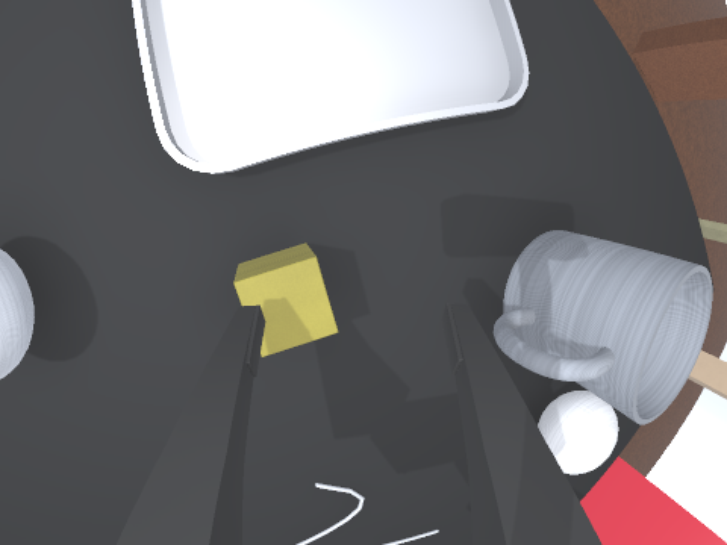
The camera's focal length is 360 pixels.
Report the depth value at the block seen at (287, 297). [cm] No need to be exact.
14 cm

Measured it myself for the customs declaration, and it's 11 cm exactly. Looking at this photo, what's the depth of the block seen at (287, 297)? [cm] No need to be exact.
11 cm

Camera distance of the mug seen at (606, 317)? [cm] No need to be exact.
11 cm

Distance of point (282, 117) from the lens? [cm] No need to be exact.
12 cm

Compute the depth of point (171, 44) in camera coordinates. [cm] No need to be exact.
10 cm

